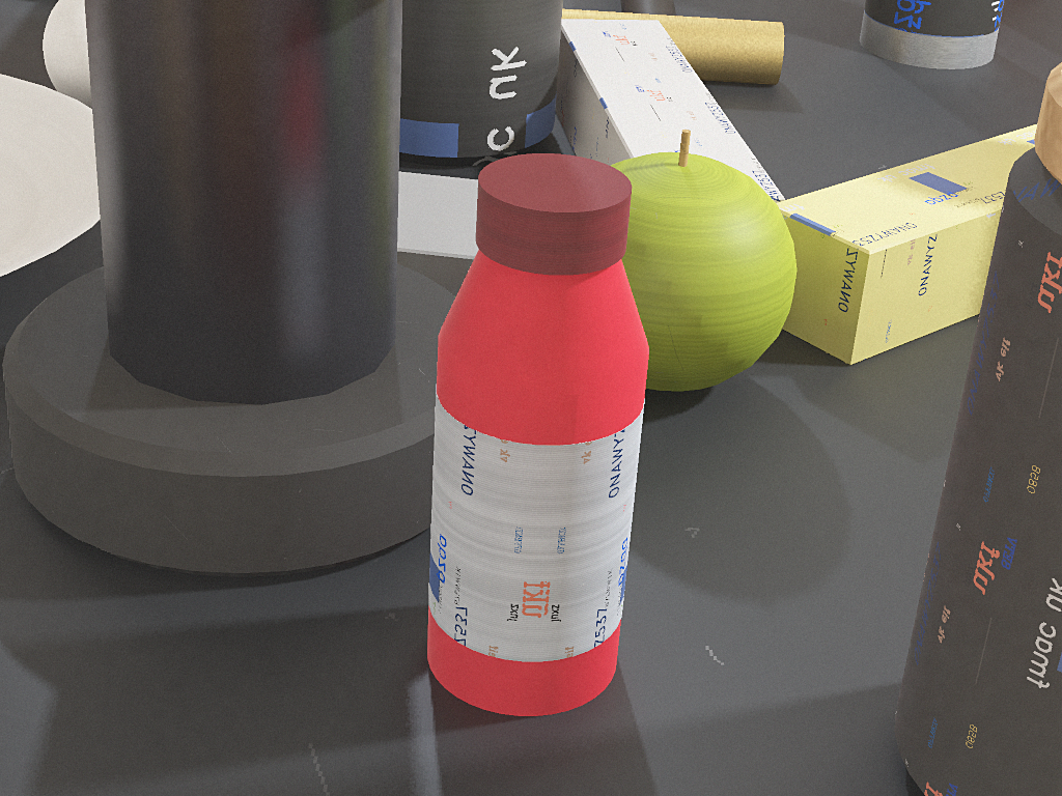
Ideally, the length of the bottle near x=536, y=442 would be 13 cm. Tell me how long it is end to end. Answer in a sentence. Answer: The span of the bottle near x=536, y=442 along its longest direction is 12.1 cm.
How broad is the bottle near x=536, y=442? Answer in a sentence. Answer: The bottle near x=536, y=442 measures 4.2 cm across.
